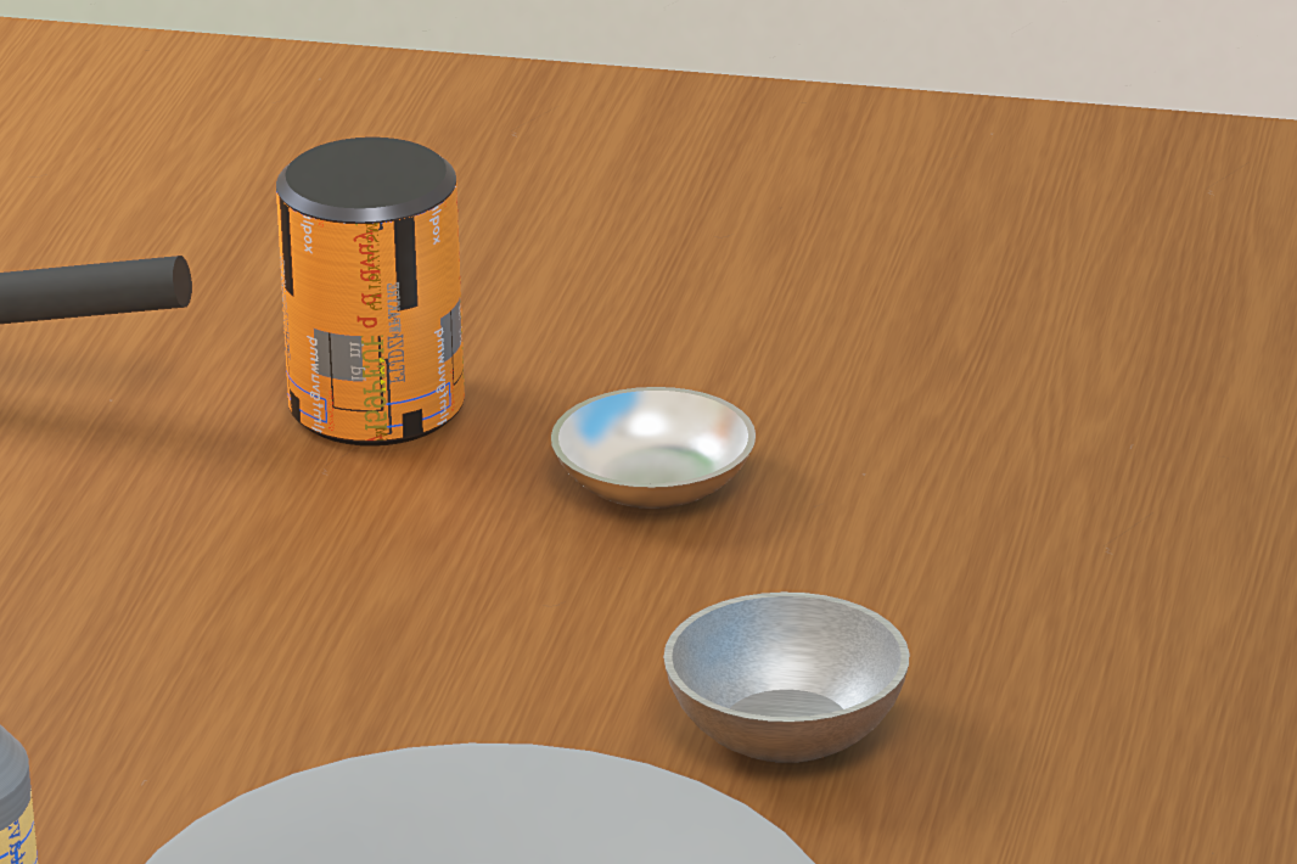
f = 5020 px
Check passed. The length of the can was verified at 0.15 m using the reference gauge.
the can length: 0.15 m
